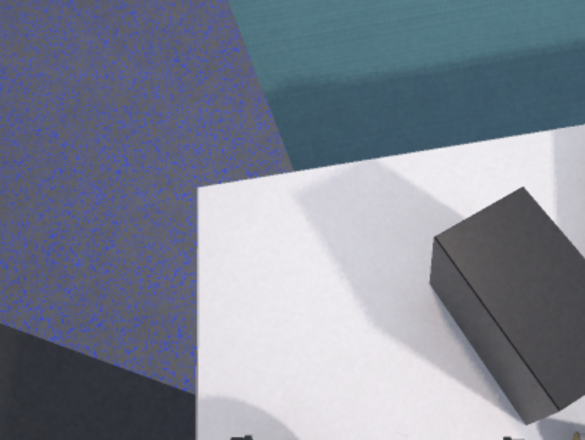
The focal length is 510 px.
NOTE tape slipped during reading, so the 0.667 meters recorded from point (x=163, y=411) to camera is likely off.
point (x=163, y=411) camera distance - 0.9 meters
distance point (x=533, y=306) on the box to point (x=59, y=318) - 1.255 meters
